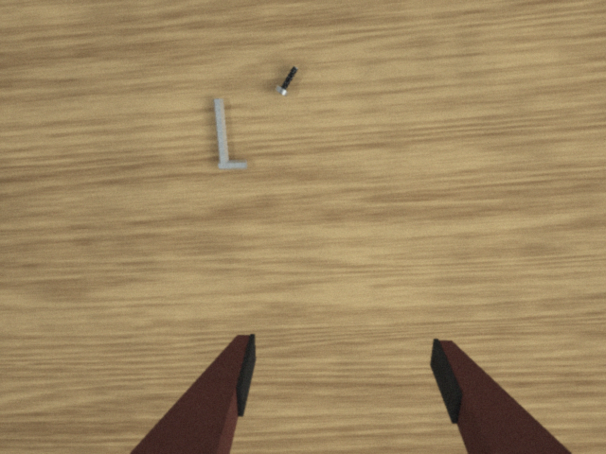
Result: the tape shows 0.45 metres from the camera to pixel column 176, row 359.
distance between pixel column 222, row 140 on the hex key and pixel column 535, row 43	0.275 metres.
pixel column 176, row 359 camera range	0.45 metres.
